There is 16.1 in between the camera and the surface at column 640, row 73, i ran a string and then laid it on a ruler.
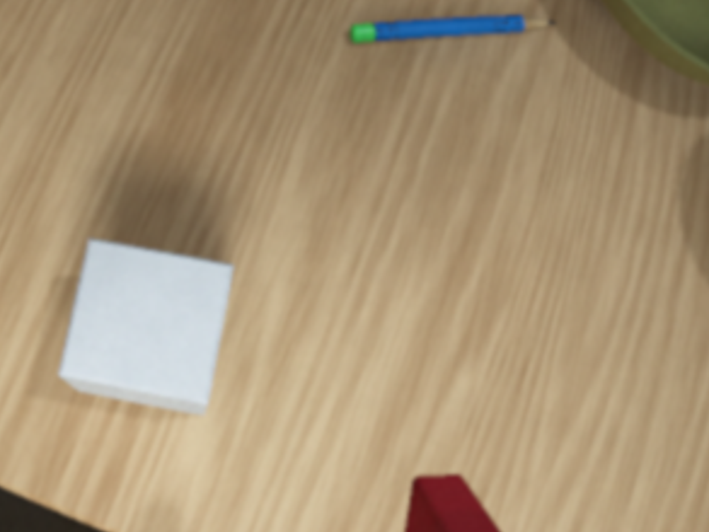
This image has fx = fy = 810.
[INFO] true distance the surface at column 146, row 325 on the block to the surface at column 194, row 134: 4.5 in
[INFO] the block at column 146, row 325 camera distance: 10.5 in
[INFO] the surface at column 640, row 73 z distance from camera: 16.1 in
